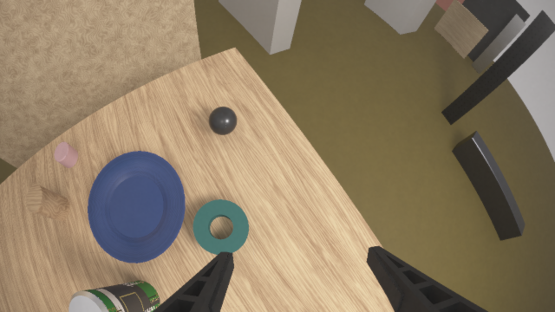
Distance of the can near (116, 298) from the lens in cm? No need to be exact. ~15 cm
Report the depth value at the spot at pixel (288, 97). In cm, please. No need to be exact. ~130 cm
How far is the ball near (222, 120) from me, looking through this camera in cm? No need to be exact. ~31 cm
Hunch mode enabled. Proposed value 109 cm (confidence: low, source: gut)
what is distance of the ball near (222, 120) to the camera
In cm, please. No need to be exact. ~31 cm
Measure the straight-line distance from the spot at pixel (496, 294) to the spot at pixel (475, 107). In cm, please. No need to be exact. ~169 cm
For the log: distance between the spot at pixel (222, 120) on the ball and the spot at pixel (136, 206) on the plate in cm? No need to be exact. ~17 cm
